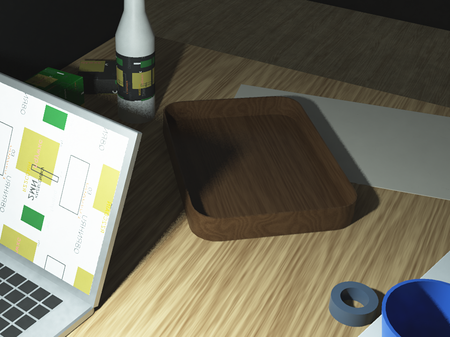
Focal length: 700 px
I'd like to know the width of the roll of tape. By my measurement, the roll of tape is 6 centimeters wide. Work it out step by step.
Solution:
Actual span ~ 6.0 cm (from the question)
No estimate is needed, so the answer is 6.0 cm.
